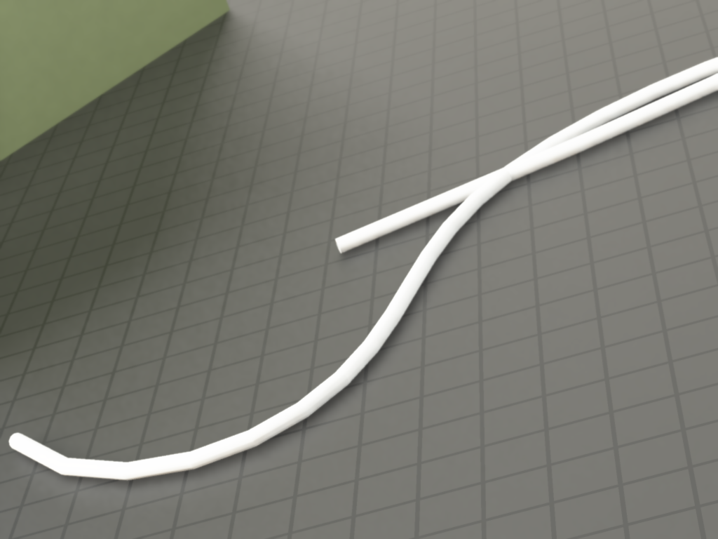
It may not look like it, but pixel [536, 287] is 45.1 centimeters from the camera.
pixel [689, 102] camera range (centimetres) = 51.1
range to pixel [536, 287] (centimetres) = 45.1
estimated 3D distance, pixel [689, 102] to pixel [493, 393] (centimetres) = 12.9
